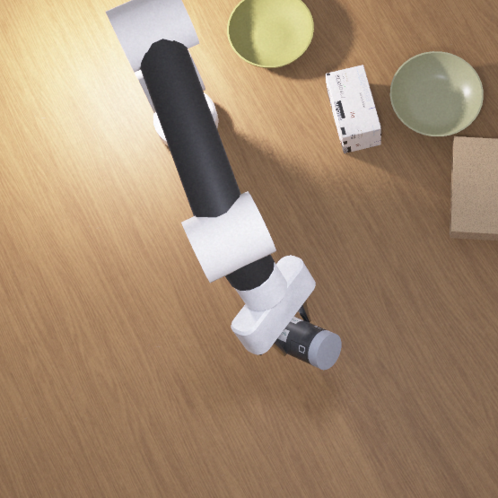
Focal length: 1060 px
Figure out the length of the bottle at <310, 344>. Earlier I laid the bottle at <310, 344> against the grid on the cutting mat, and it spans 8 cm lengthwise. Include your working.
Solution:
Actual span = 8.0 cm (as stated)
There's nothing to calculate: the length is 8.0 cm.
